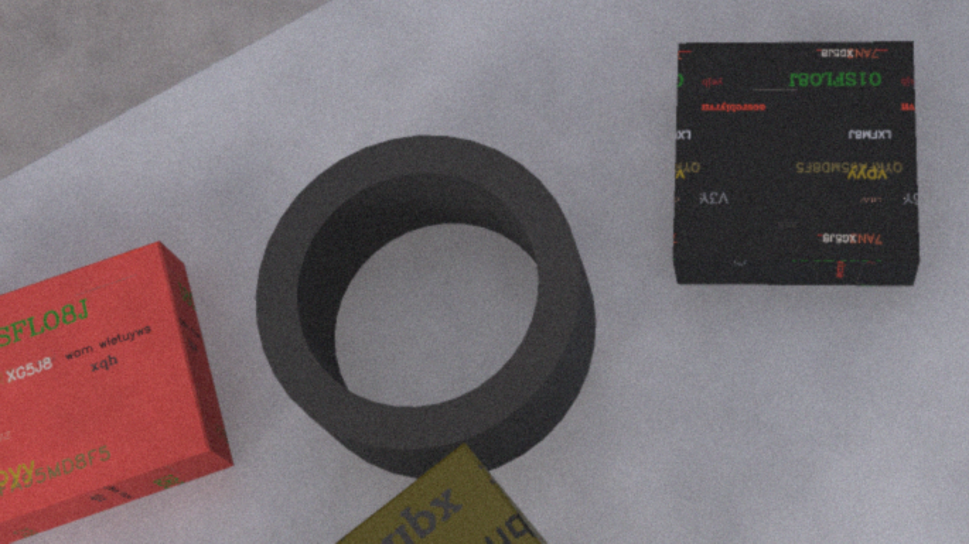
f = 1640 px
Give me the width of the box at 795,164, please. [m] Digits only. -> 0.078
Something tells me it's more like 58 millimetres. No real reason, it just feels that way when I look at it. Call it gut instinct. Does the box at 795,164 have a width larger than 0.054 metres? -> Yes
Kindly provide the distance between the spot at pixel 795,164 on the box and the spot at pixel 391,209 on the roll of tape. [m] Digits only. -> 0.134
